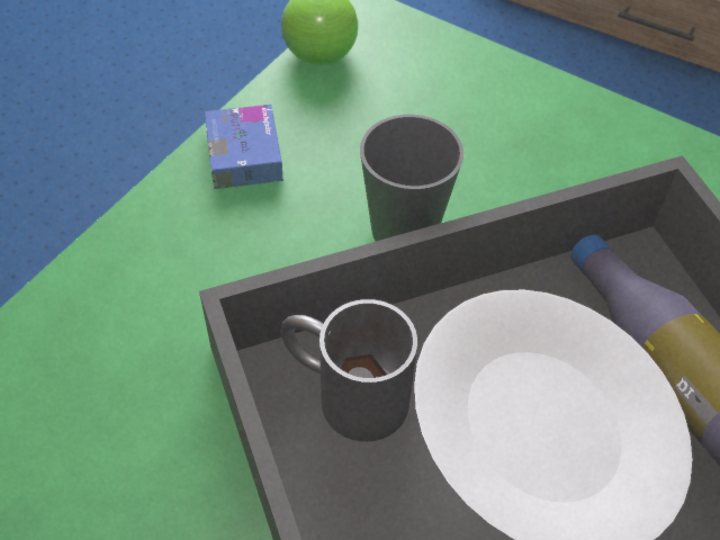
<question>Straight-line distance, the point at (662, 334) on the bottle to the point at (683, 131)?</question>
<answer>29.4cm</answer>
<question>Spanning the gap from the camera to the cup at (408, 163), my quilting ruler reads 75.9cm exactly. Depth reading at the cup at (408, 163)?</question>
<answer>75.9cm</answer>
